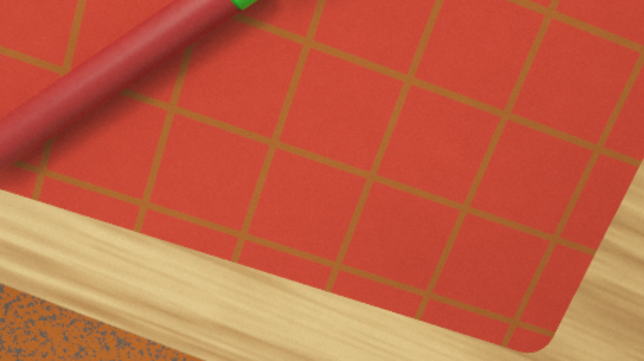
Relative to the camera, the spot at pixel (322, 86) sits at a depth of 20 centimeters.
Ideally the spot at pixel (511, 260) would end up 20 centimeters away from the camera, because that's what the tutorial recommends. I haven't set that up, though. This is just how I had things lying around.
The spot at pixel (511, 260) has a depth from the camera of 22 centimeters.
